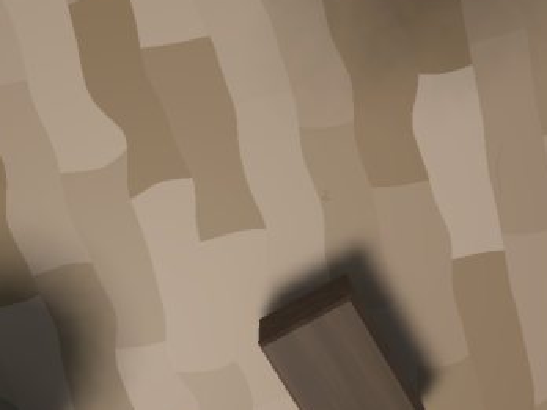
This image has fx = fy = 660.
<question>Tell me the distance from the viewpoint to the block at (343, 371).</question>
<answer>around 25.8 cm</answer>
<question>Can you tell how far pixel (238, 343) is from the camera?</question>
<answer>around 28.1 cm</answer>
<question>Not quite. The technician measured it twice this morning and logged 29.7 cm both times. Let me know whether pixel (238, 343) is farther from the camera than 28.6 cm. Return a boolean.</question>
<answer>true</answer>
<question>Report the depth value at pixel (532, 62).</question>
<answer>around 26.1 cm</answer>
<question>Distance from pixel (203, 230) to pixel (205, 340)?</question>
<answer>around 5 cm</answer>
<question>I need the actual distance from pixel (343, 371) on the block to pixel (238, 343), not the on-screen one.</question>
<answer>around 5 cm</answer>
